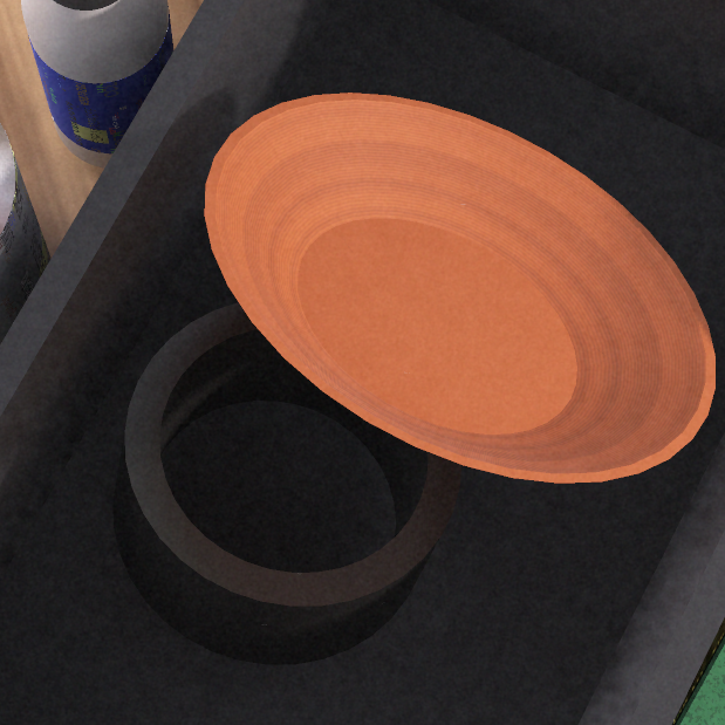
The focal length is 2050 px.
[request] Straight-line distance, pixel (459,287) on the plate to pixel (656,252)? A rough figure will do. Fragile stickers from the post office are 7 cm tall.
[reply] about 6 cm
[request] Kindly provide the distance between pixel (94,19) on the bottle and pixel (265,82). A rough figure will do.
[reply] about 9 cm
